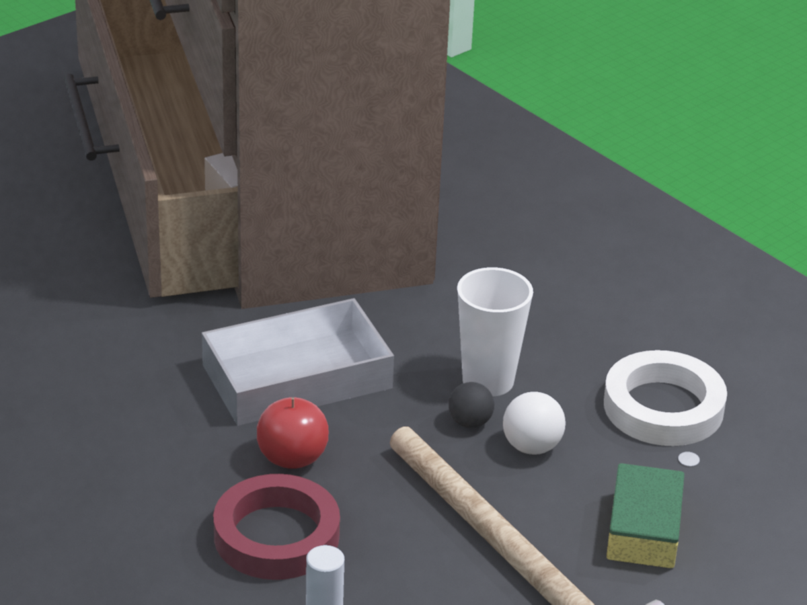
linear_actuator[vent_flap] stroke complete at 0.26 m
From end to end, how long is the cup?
0.11 m
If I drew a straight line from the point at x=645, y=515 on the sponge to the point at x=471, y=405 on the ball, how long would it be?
0.21 m
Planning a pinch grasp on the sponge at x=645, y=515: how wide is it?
0.06 m
